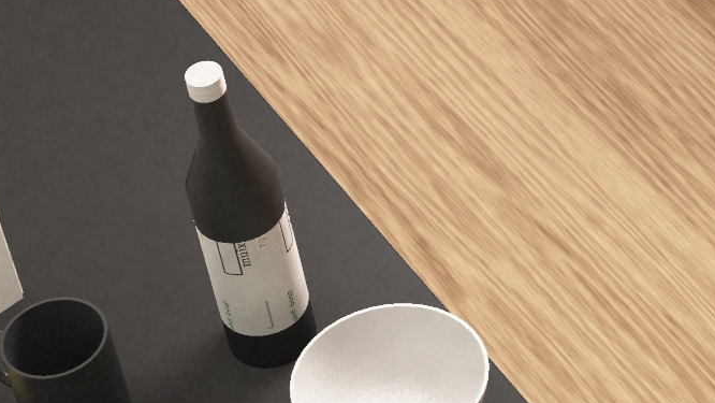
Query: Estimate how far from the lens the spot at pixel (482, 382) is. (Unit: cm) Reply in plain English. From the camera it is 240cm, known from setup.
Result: The camera is 240cm from the spot at pixel (482, 382).
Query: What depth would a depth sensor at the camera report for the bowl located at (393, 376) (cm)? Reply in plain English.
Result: It's 246cm away.
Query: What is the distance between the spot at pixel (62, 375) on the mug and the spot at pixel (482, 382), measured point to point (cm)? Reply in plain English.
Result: 31cm
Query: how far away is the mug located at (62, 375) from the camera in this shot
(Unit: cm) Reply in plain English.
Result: 241cm.
